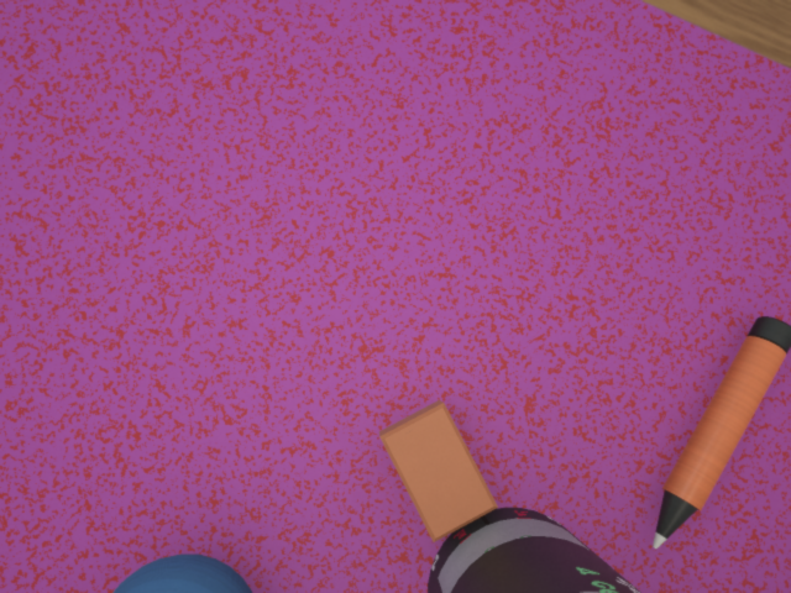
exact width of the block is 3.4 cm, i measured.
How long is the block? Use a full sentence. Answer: The true length of the block, not its pixel size, is 5.7 cm.
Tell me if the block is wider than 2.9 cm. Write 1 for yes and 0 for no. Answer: 1
